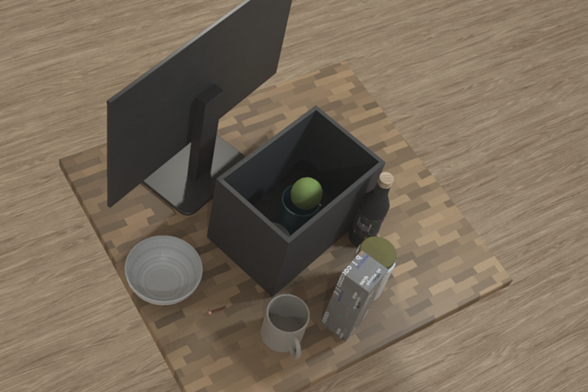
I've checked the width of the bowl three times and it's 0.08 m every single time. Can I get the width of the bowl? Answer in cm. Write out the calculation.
Real size = 8.0 cm (from the question)
Answer: 8.0 cm
